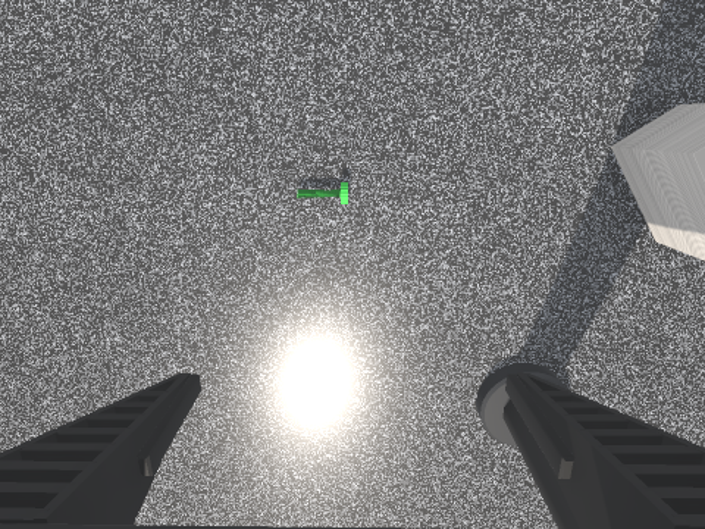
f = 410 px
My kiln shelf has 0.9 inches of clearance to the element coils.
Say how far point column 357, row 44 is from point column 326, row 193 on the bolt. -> 4.7 inches.
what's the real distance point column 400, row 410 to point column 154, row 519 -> 13.4 inches.
